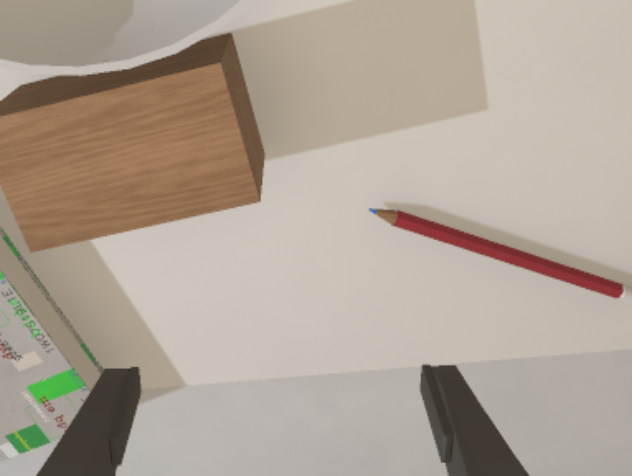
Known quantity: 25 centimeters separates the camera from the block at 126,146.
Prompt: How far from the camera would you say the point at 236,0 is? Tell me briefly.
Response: 22.5 centimeters from the camera.

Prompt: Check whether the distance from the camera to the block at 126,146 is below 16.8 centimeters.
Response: No.

